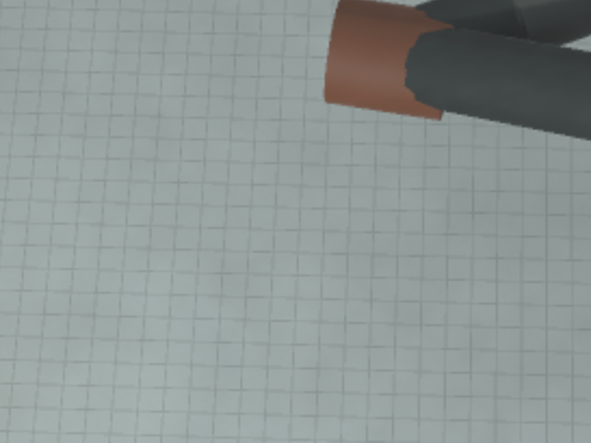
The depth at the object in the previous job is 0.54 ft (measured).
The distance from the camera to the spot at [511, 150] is 5 ft.
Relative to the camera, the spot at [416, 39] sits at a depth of 4 ft.
